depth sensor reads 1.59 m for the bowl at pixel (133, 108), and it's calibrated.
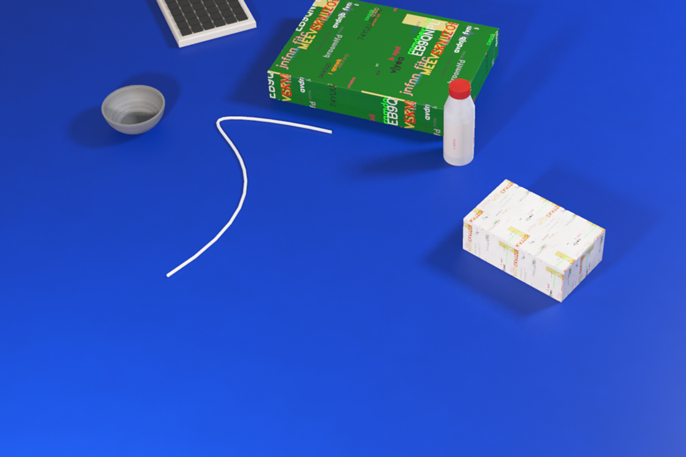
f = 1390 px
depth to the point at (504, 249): 1.37 m.
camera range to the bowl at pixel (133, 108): 1.59 m.
